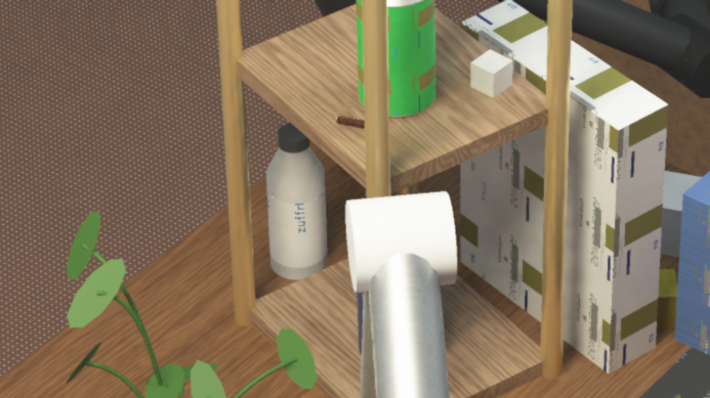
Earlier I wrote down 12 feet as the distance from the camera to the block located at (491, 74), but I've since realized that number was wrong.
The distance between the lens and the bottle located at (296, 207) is 9.6 feet.
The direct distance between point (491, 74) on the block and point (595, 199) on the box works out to 0.5 feet.
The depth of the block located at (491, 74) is 8.8 feet.
